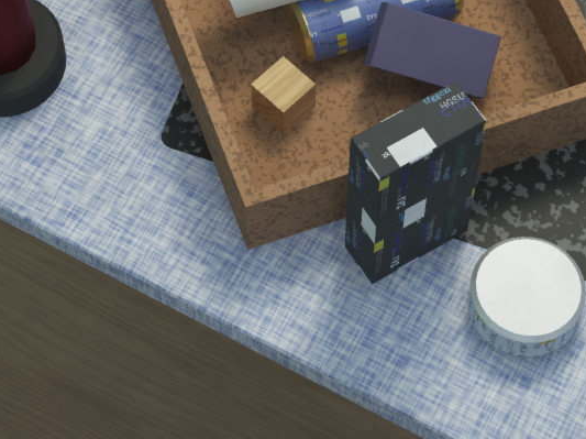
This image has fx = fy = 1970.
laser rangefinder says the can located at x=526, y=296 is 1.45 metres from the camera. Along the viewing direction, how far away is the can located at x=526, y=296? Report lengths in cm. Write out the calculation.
Depth ≈ 145.0 cm (from the question)
So the depth is 145.0 cm.
